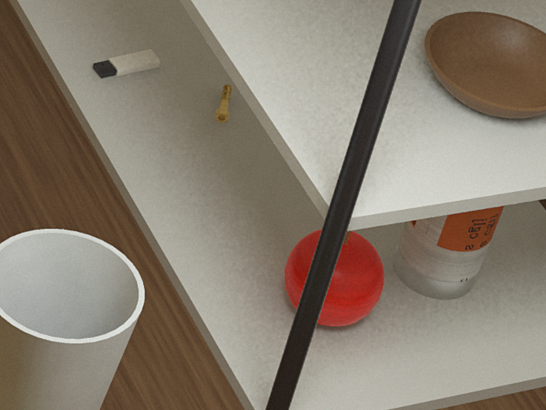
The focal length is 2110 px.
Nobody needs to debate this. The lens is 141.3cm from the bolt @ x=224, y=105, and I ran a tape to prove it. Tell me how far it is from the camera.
141.3cm, going by the figure you gave.
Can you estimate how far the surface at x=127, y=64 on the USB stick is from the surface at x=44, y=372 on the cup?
I get 37.7cm.
